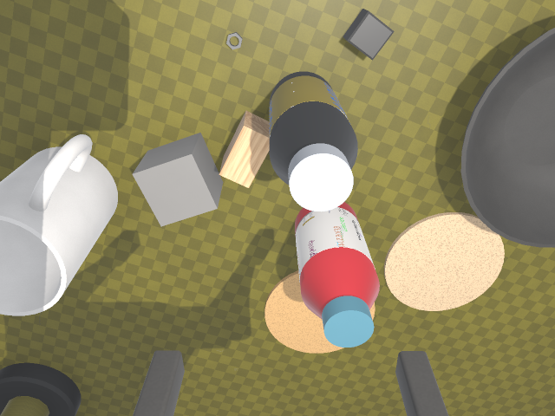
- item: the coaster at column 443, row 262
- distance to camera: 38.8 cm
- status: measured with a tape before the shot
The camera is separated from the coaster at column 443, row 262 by 38.8 cm.
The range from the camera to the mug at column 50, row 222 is 26.3 cm.
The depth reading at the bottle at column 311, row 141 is 21.5 cm.
